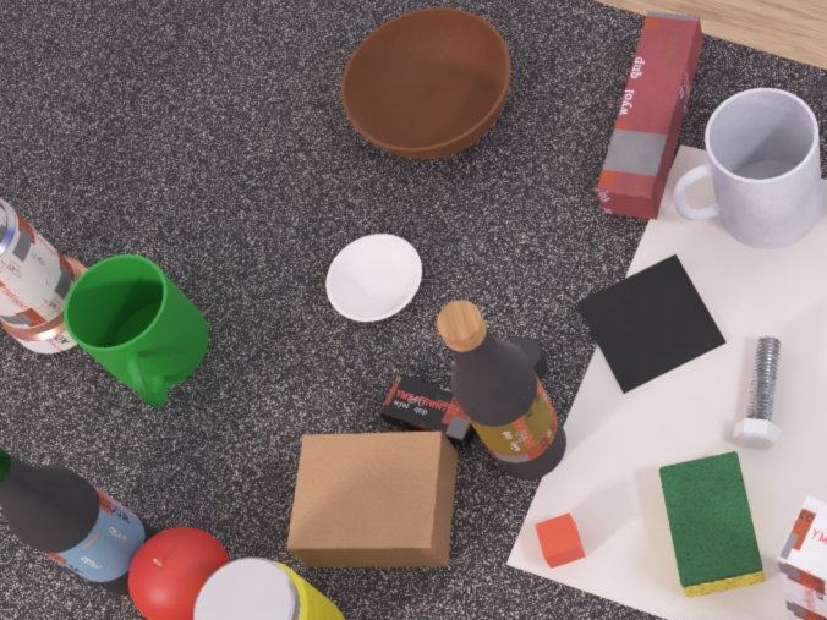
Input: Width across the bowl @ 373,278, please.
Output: About 3.3 inches.
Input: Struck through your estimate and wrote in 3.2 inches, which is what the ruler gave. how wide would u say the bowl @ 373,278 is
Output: 3.2 inches.
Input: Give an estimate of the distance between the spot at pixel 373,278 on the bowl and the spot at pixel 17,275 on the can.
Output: About 11.1 inches.
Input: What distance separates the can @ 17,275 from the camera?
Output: About 45.2 inches.
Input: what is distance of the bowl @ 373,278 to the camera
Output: About 48 inches.
